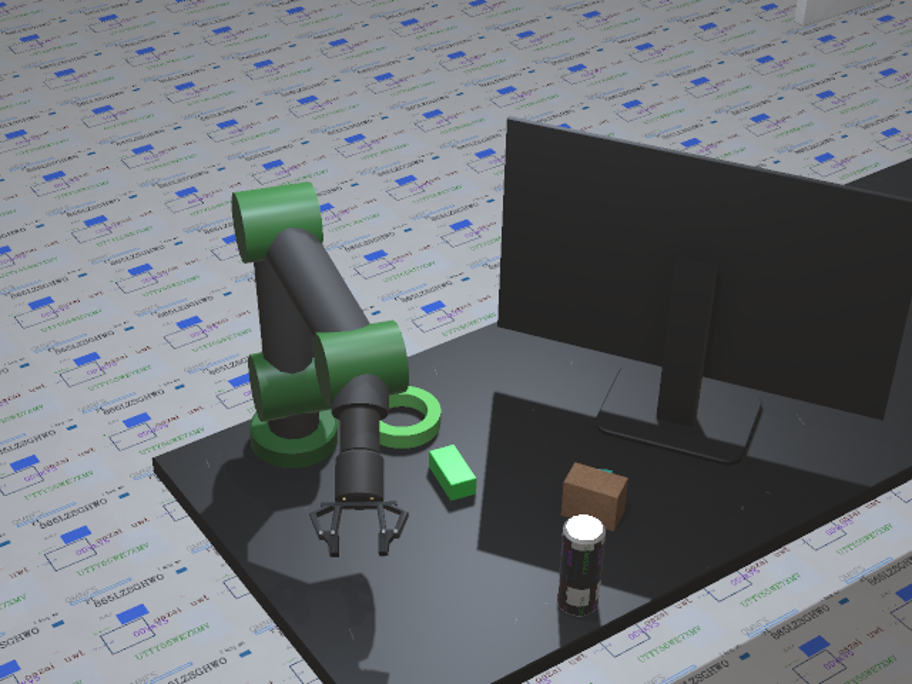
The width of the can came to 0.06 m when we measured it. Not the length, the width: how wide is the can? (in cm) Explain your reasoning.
Real size ≈ 6.0 cm (given)
No estimate is needed, so the answer is 6.0 cm.
